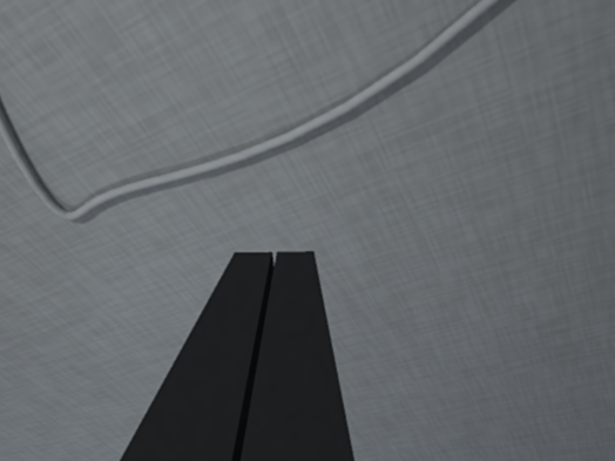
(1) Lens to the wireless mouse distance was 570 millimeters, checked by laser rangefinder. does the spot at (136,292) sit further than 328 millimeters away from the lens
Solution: yep
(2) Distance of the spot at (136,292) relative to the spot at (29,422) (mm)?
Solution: 258 millimeters
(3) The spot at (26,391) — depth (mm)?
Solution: 486 millimeters
